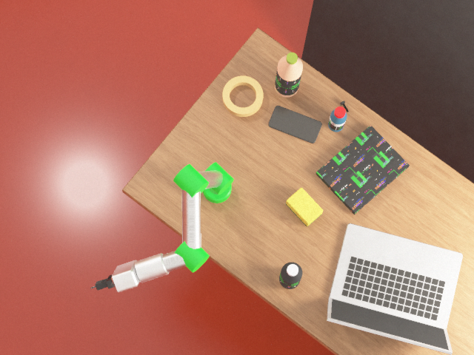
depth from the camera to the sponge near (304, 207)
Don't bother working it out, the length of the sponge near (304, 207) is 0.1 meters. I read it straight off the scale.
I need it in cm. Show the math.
Actual size = 10.0 cm (from the question)
Edge pixels: (292, 194), (315, 219)
Apparent size = sqrt((315 - 292)^2 + (219 - 194)^2) = 34 px
Focal length ≈ 1220 px
Depth = focal length * actual size / apparent size = 1220 * 10.0 / 34 = 358.8 cm
